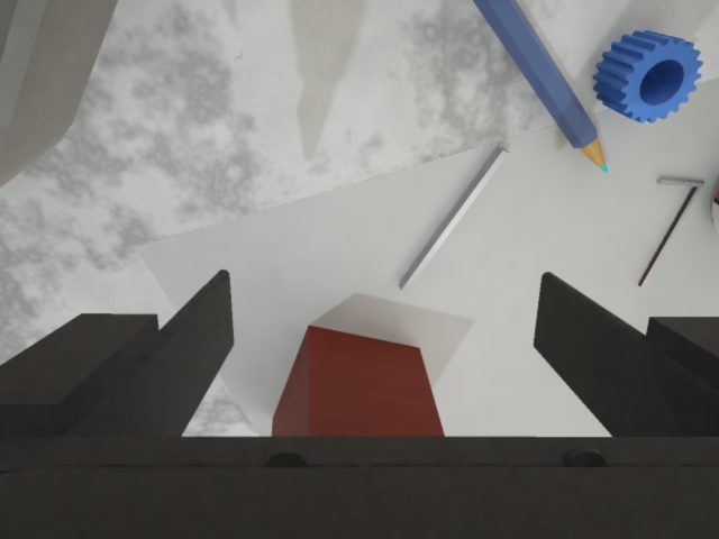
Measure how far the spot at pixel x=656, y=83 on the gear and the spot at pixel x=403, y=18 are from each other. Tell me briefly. 9.6 cm or so.
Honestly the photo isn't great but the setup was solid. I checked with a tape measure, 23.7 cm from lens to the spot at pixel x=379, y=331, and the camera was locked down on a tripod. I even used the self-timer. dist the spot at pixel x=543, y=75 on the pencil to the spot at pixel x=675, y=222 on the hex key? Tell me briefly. I get 10.6 cm.
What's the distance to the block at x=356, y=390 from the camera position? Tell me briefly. That's 20.5 cm.
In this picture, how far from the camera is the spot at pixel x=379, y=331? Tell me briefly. 23.7 cm, as you mentioned.
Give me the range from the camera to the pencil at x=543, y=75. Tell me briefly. It's 16.3 cm away.
